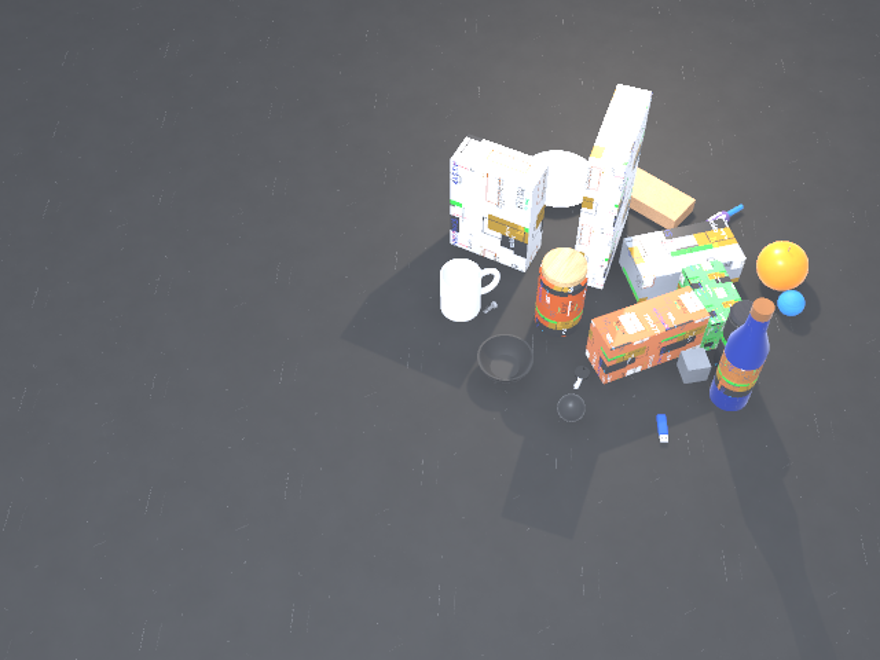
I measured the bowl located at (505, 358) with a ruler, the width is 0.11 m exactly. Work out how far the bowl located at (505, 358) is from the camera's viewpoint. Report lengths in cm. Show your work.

Real size = 11.0 cm (from the question)
Opposite edges: (477, 358), (532, 358)
Apparent size = 532 - 477 = 55 px
Focal length ≈ 1070 px
Distance from the camera = focal length · real size / apparent size = 1070 · 11.0 / 55 = 214.0 cm
